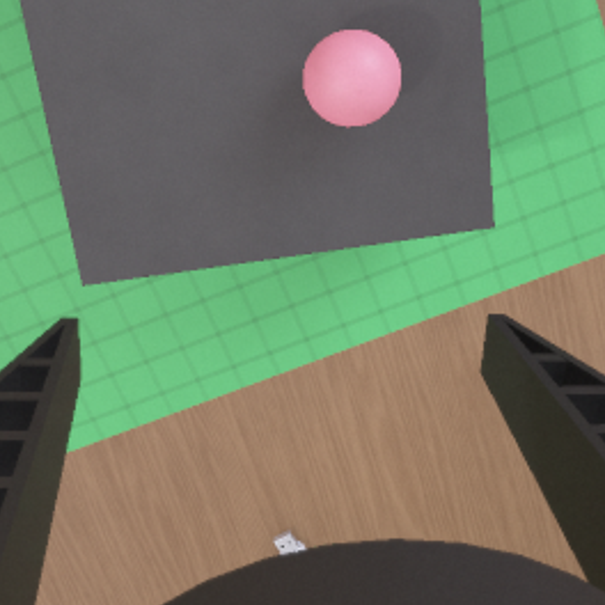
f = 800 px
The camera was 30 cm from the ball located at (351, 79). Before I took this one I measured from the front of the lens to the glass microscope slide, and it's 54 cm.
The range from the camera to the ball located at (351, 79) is 30 cm.
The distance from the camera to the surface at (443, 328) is 50 cm.
